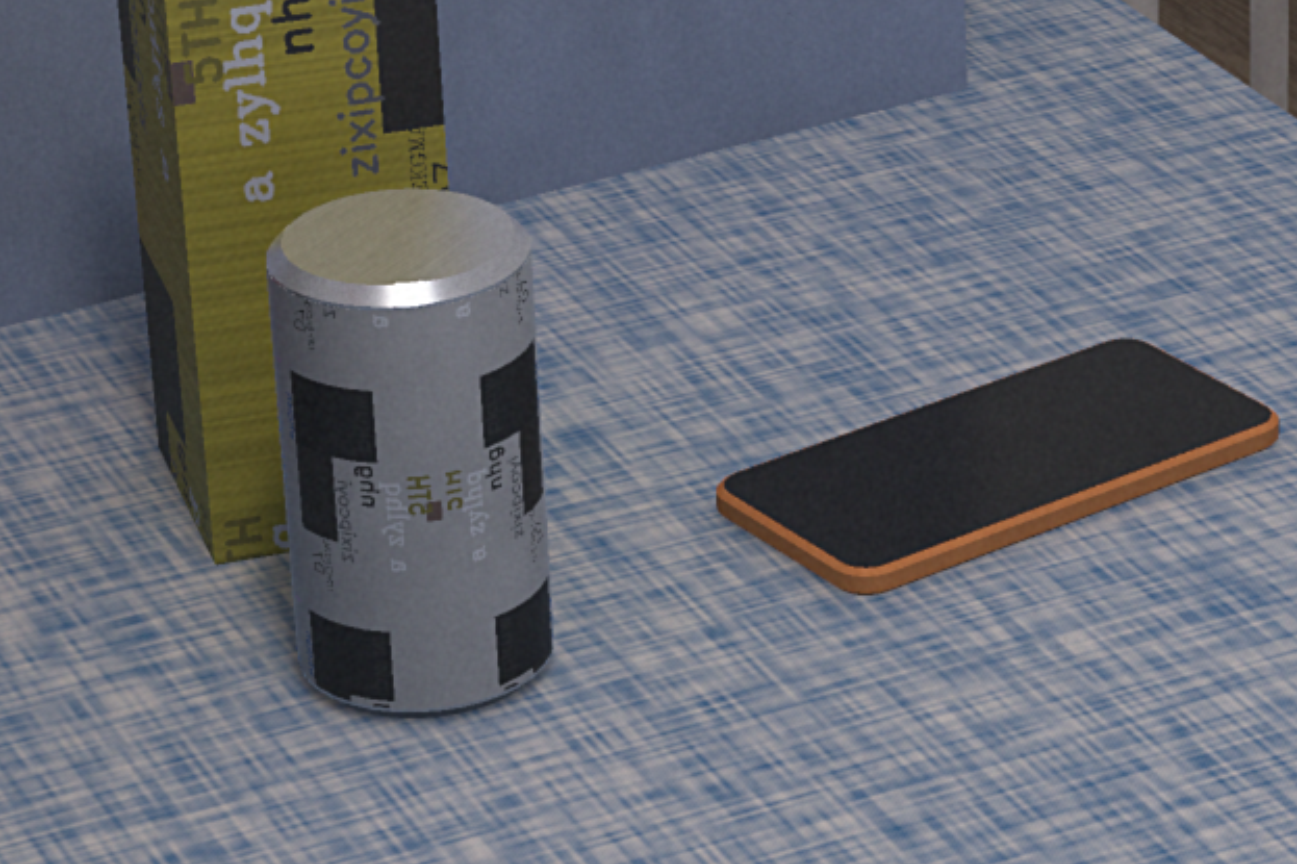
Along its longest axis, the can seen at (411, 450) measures 0.13m.
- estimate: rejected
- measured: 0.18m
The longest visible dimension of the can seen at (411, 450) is 0.18m.
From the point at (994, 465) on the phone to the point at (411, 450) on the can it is 0.27m.
